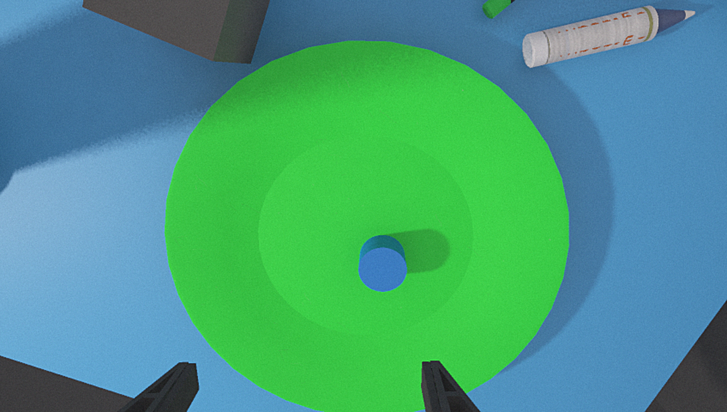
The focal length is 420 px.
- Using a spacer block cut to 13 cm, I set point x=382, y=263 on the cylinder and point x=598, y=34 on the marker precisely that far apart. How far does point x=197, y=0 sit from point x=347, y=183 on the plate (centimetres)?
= 9.6
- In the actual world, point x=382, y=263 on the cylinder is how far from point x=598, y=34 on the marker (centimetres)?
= 13
